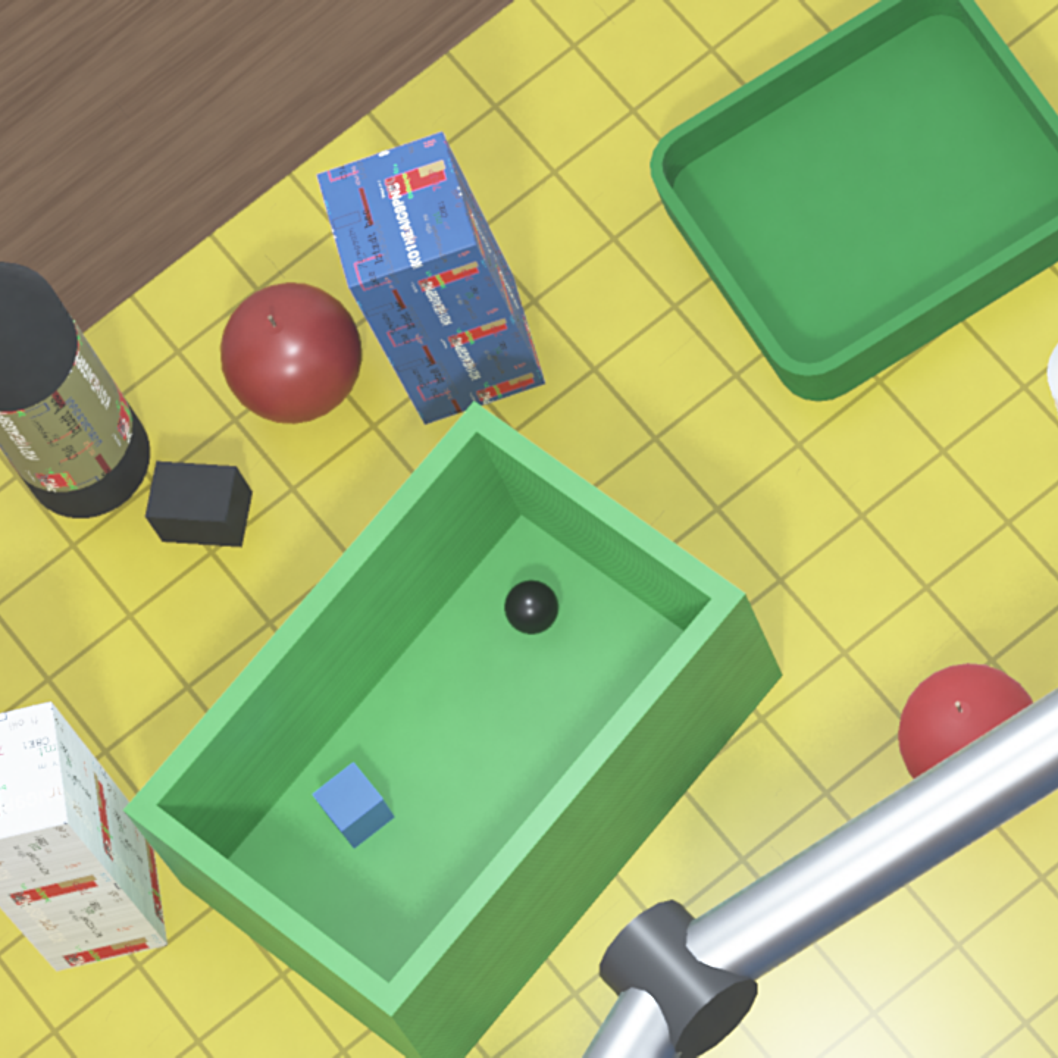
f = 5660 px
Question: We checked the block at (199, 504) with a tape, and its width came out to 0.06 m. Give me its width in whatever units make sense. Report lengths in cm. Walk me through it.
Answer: True span ≈ 6.0 cm, as given
No estimate is needed, so the answer is 6.0 cm.
